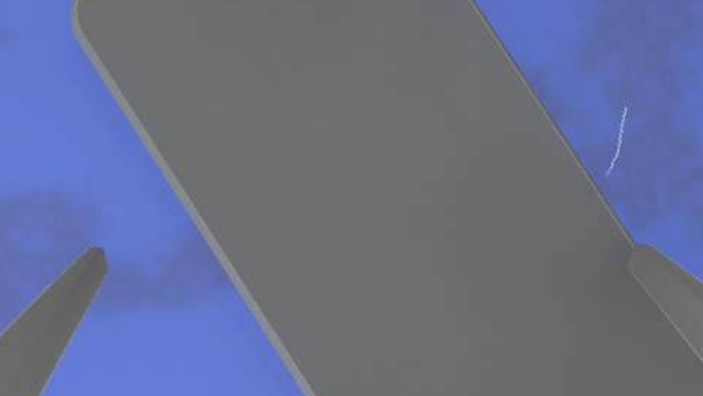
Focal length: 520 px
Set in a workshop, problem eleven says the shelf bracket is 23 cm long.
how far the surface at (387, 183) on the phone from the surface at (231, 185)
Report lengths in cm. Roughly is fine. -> 3 cm
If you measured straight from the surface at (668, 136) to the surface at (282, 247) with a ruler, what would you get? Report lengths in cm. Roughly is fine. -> 9 cm
